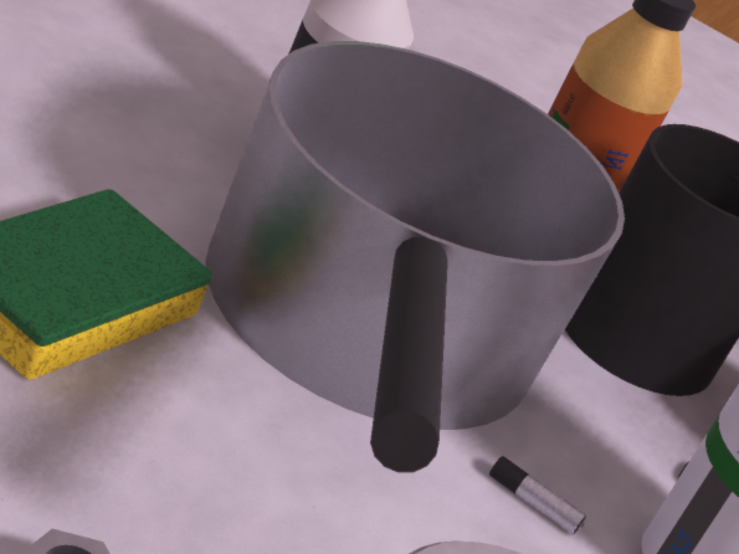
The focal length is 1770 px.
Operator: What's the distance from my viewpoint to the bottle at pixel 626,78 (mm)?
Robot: Roughly 918 millimetres
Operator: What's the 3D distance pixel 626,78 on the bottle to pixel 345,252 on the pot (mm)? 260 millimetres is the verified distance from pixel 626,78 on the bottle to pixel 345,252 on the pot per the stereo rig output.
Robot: 260 millimetres
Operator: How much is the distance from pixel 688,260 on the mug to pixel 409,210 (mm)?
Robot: Roughly 149 millimetres
